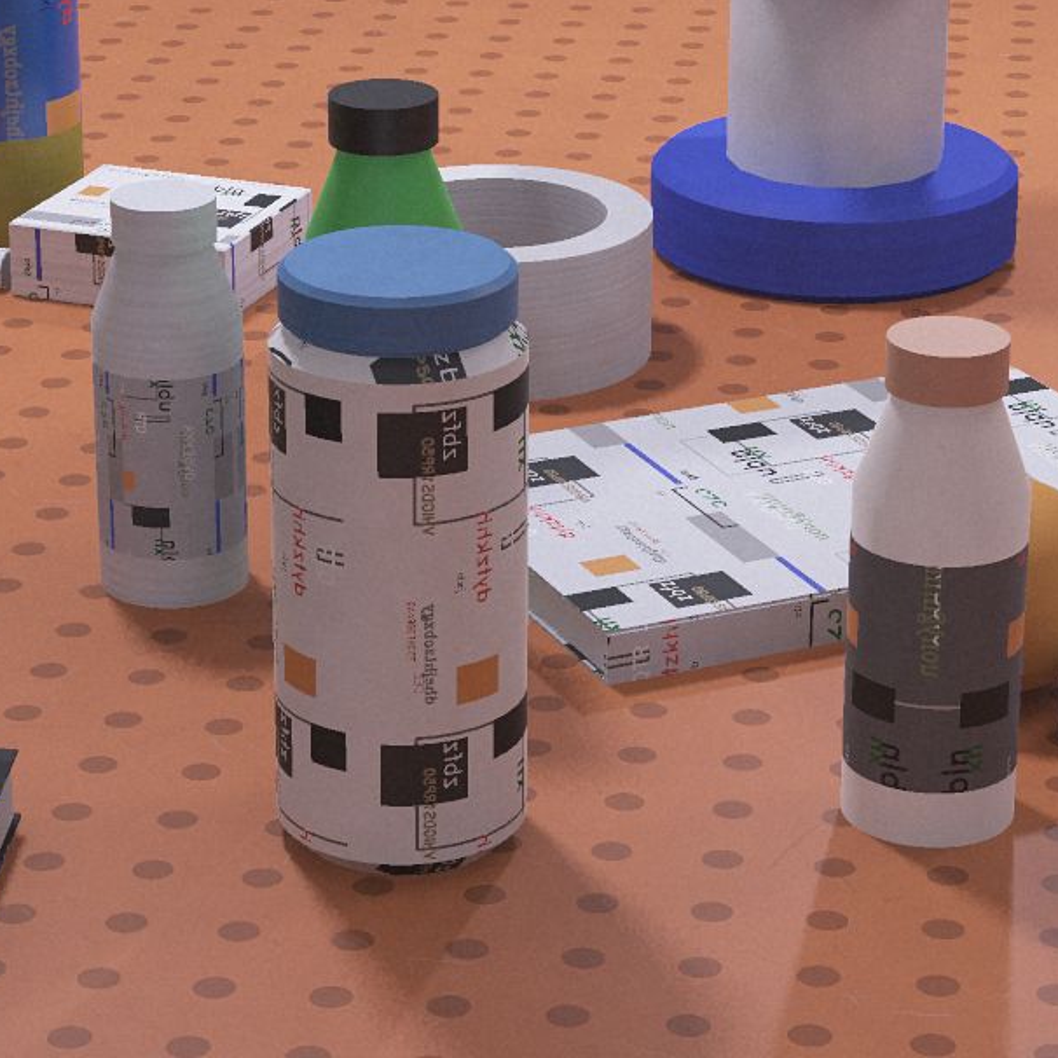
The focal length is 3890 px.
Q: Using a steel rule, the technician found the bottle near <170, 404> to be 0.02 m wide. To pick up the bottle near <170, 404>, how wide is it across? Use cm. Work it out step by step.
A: Real span = 2.0 cm (as stated)
Answer: 2.0 cm
